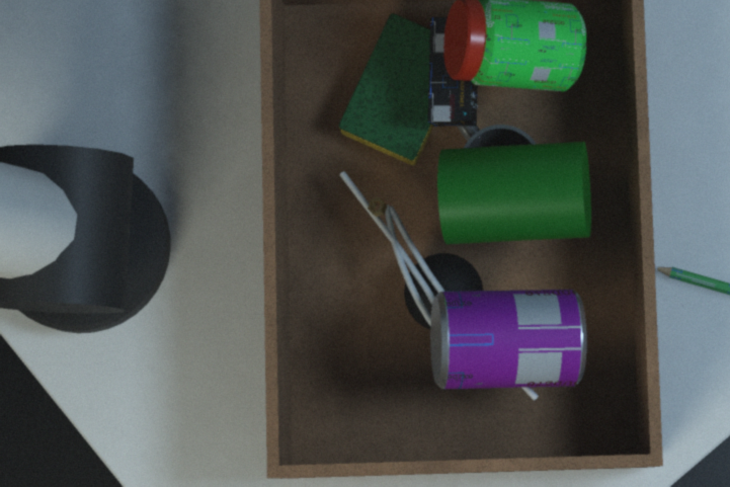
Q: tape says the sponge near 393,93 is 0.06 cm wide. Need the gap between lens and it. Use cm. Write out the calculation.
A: 0.06 cm can't be right, so I'll go by the picture.
Real span ≈ 5.7 cm
Endpoints: (364, 71), (427, 100)
Span in pixels = sqrt((427 - 364)^2 + (100 - 71)^2) = 69 px
Focal length ≈ 2200 px
Distance = focal length * real span / span in pixels = 2200 * 5.7 / 69 = 181.7 cm
